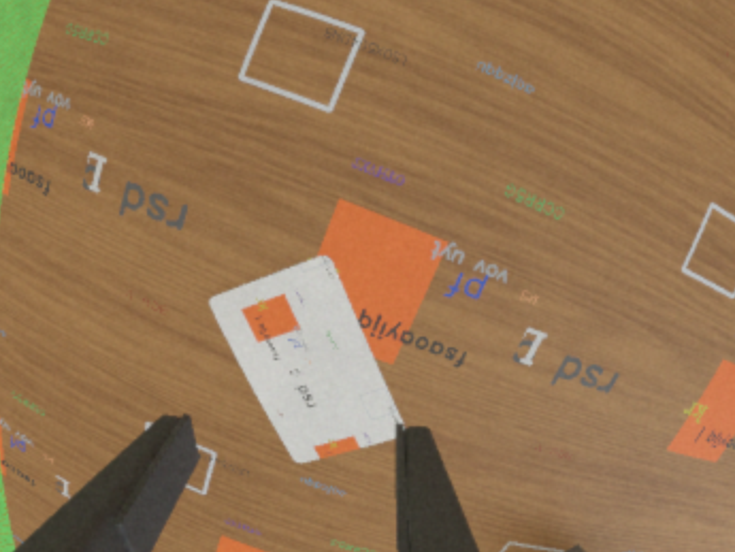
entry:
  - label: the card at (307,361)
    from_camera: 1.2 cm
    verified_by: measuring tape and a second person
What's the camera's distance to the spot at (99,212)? 17.9 cm
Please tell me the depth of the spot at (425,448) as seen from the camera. 9.7 cm
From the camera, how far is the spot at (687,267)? 17.1 cm
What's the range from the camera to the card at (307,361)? Roughly 19.1 cm. The 1.2 cm figure must have the wrong number or unit.
